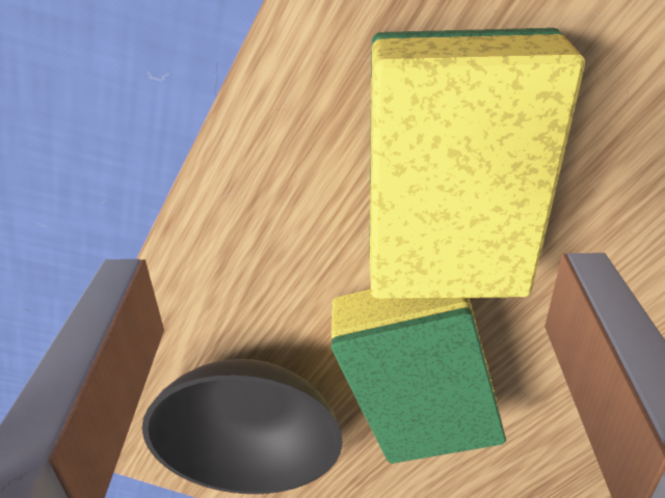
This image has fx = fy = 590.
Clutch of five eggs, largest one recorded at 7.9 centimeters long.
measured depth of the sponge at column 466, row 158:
19.8 centimeters
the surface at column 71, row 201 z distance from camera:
24.7 centimeters
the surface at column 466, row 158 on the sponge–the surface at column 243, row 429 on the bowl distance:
21 centimeters
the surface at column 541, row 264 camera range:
26.2 centimeters
